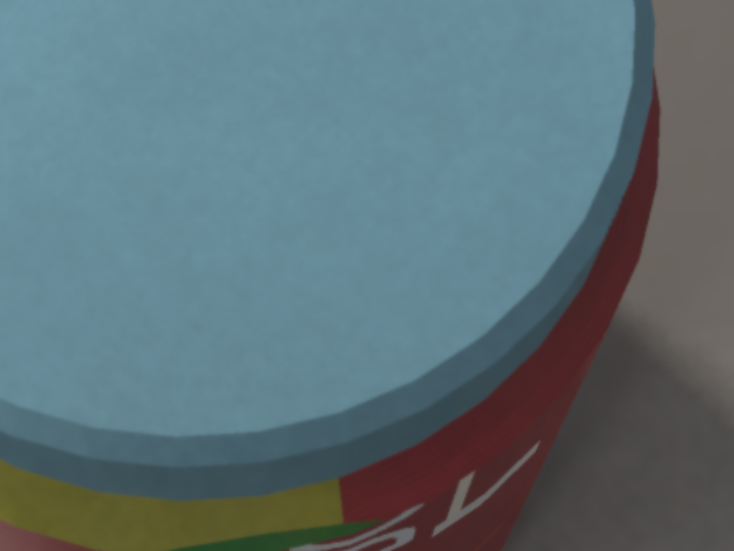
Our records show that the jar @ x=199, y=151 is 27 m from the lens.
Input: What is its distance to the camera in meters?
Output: That 27 m doesn't fit this picture. I'd estimate 0.187 m.
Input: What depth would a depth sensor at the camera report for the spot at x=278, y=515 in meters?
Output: I'd say 0.195 m.
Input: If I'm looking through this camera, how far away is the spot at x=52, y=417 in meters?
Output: Somewhere near 0.179 m.
